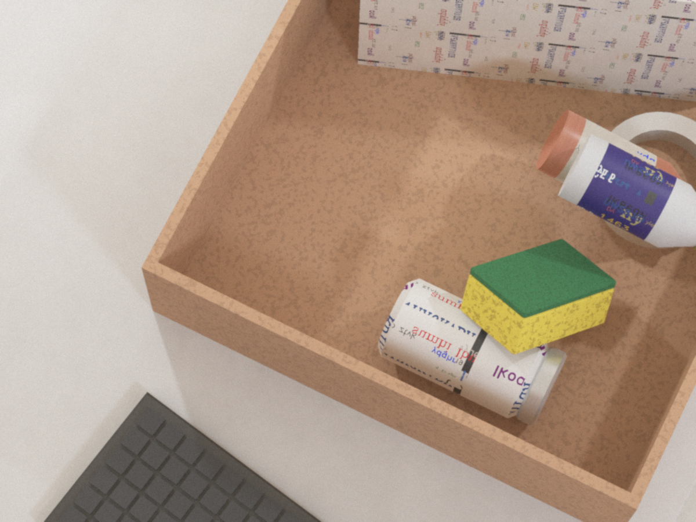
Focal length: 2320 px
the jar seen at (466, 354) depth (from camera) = 5.7 ft.
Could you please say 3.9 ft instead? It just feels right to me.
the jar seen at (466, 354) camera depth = 5.7 ft.
